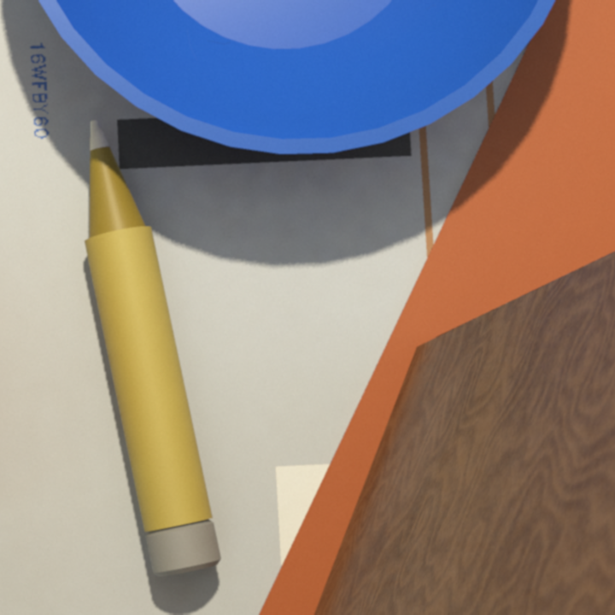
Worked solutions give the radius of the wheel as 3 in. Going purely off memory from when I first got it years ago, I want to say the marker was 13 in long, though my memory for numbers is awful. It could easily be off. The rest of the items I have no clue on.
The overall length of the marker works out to 4 in.
